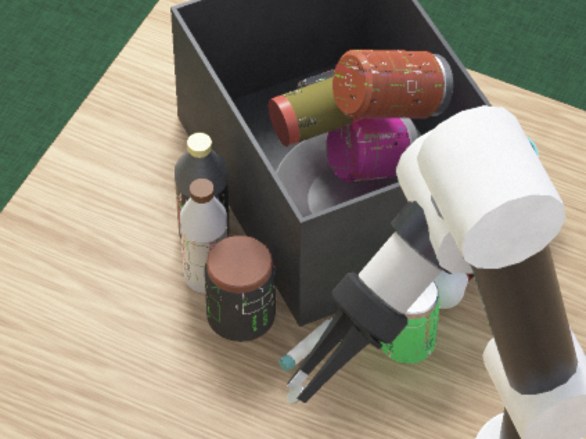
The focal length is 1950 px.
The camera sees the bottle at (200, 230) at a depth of 8.1 ft.
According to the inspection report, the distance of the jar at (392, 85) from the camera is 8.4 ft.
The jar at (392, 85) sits 8.4 ft from the camera.
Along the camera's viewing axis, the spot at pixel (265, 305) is 8.4 ft out.
